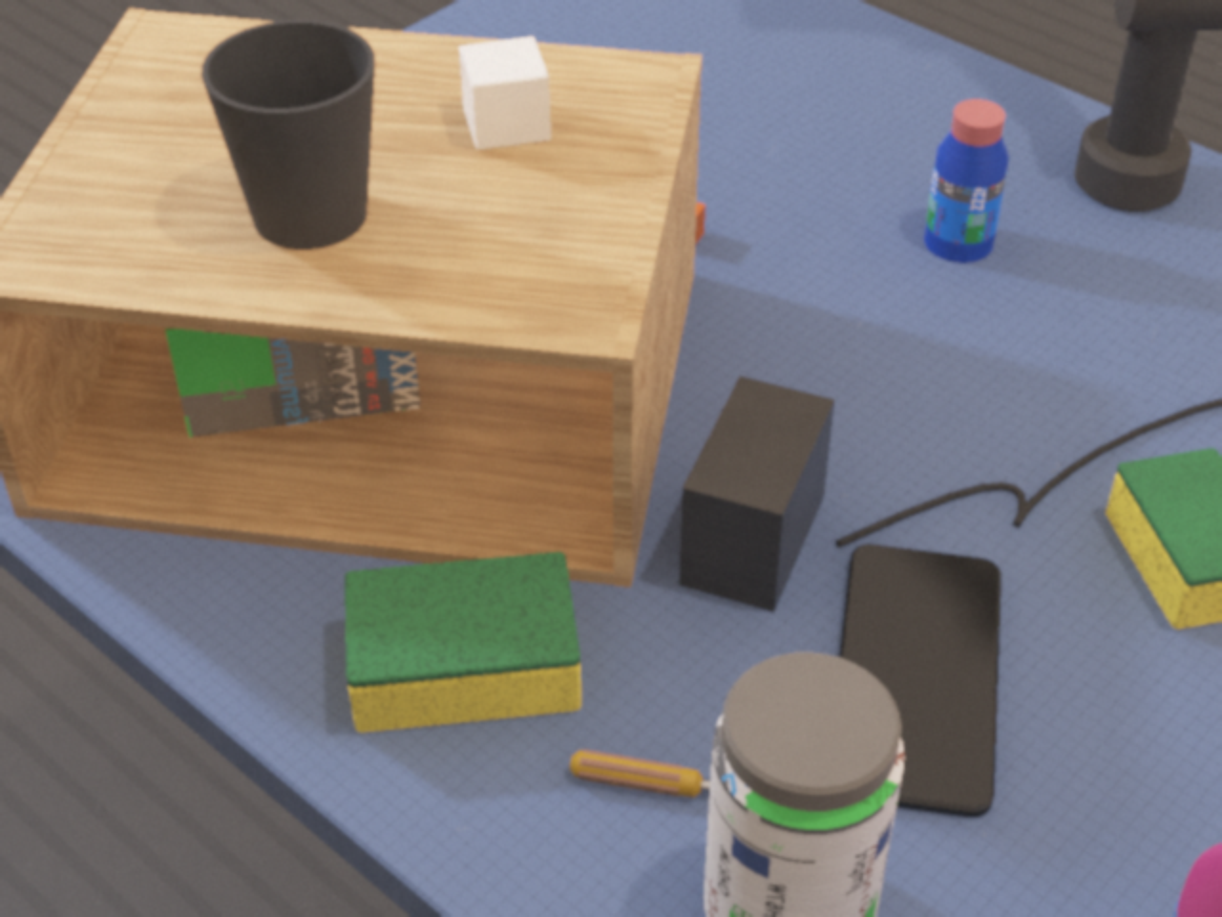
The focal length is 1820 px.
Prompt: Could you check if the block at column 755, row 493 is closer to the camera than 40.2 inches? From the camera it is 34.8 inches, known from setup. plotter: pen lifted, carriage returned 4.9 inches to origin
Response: yes

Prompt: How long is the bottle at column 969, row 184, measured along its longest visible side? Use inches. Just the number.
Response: 4

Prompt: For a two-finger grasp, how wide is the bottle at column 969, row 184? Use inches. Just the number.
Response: 1.6

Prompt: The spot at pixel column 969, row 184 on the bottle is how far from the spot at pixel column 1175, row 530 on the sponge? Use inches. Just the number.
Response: 10.9

